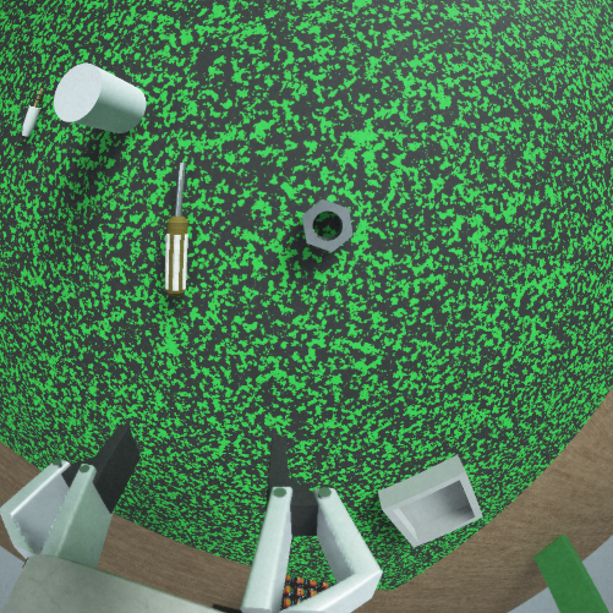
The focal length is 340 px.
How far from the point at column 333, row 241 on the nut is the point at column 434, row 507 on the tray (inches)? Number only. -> 10.9
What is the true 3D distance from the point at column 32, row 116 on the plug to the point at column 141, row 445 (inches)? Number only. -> 10.8
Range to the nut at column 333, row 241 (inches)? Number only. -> 7.1
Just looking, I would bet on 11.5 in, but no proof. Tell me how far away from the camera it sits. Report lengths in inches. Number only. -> 7.1
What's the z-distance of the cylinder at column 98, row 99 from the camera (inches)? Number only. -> 4.6
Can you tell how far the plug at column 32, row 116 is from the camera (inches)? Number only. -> 5.9
